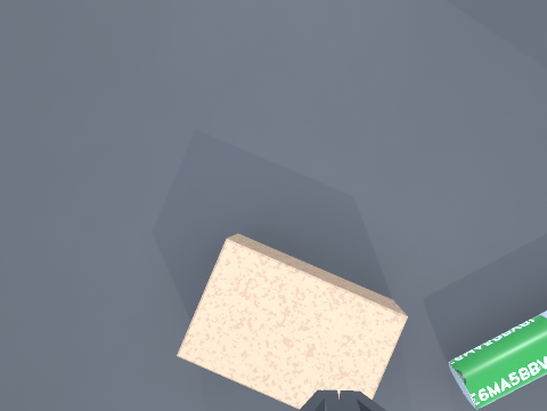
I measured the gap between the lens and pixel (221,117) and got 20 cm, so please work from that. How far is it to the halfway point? That would be 10 cm.
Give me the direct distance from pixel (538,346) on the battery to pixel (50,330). Taking depth into account, pixel (538,346) on the battery and pixel (50,330) are 22 cm apart.
